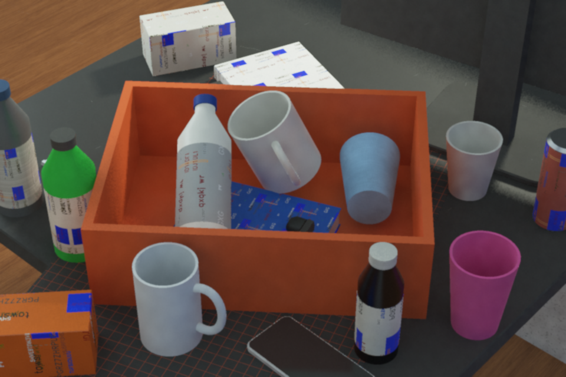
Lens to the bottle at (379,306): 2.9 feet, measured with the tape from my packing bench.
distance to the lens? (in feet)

2.9

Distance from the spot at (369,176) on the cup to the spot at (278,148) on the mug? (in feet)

0.3

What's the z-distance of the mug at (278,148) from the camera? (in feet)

3.3

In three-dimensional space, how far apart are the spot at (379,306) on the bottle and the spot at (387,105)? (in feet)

0.9

